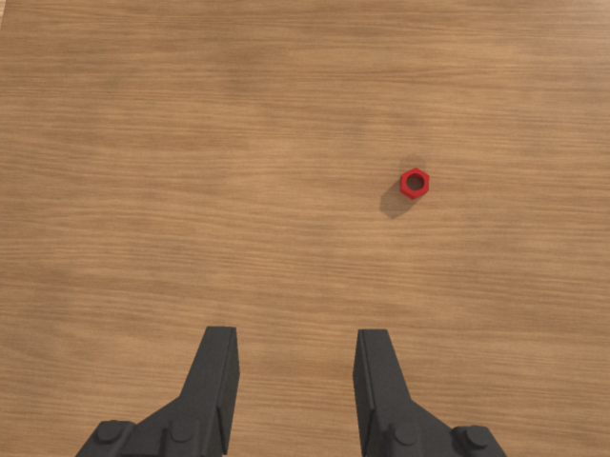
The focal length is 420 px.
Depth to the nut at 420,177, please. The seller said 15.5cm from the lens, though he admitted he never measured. 20.5cm
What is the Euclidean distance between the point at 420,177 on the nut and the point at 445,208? 2cm
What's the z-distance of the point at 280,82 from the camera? 22.4cm
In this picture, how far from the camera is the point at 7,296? 21.6cm
